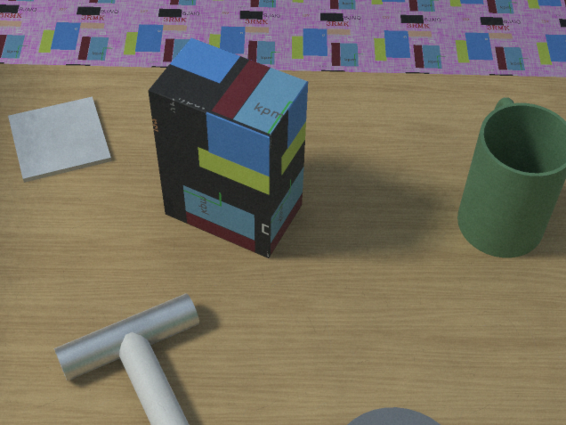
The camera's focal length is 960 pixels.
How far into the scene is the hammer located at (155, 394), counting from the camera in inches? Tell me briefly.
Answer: The depth is 28.3 inches.
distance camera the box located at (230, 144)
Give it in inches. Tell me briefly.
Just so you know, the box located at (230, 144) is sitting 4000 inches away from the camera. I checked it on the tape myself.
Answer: Roughly 28.5 inches. The 4000 inches figure must have the wrong number or unit.
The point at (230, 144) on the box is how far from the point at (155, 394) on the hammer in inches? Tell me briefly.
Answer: Close to 7.6 inches.
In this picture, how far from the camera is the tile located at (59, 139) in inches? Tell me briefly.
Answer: Roughly 35 inches.
